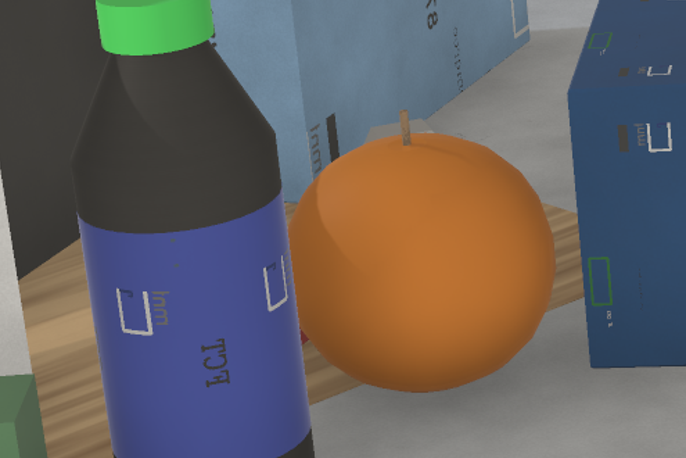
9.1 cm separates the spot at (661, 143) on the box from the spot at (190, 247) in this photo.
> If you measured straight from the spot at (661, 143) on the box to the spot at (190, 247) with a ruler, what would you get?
9.1 cm
